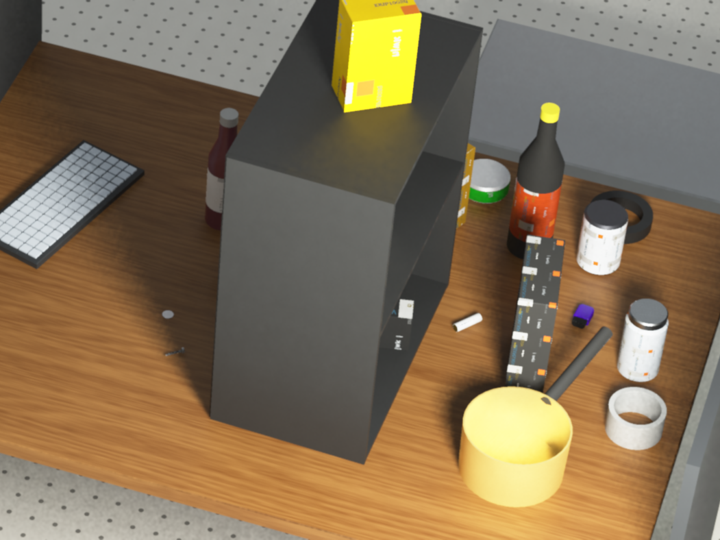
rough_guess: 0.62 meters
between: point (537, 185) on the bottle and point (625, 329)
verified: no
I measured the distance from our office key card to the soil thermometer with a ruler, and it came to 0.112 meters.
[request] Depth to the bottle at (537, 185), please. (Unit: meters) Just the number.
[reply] 4.93
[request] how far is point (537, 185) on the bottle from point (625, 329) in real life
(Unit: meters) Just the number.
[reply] 0.3
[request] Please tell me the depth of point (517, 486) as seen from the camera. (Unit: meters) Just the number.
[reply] 4.6
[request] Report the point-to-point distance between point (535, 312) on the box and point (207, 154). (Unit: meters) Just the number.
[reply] 0.79
